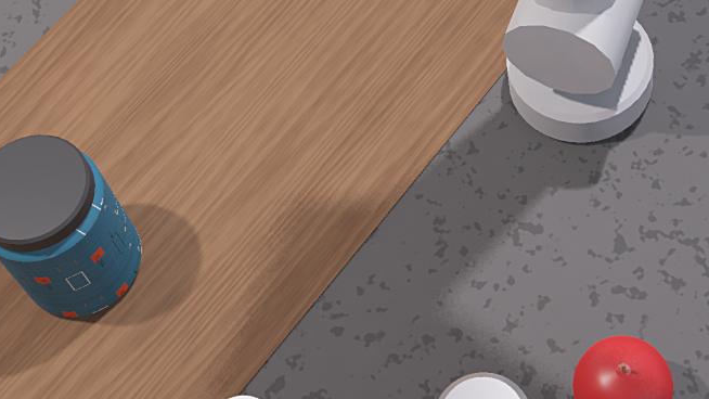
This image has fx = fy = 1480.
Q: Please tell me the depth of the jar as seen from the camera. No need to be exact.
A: 35 inches.
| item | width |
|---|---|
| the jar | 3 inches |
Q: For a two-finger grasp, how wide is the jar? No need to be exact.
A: 3 inches.
